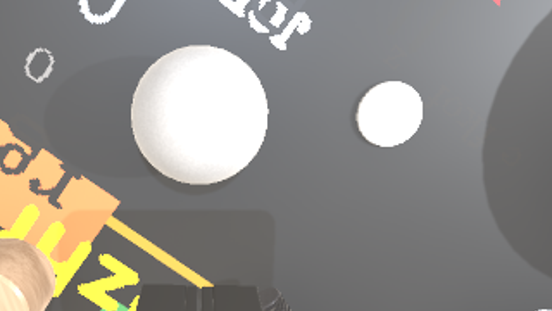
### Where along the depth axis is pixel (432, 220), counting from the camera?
17.6 centimetres

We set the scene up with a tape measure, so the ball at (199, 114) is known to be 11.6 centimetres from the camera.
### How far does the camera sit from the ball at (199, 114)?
11.6 centimetres

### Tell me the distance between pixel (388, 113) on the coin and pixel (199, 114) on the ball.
7.4 centimetres

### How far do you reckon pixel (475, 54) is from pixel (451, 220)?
5.7 centimetres

